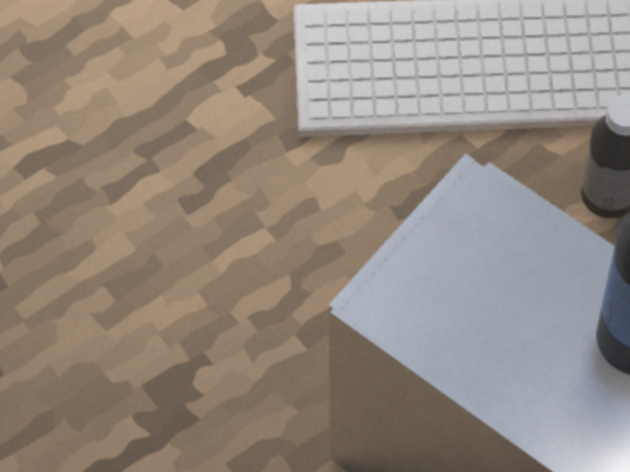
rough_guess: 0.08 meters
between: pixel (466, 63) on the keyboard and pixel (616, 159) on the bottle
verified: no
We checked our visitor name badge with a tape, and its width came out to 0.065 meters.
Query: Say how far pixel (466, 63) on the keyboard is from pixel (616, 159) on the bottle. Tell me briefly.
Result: 0.2 meters or so.
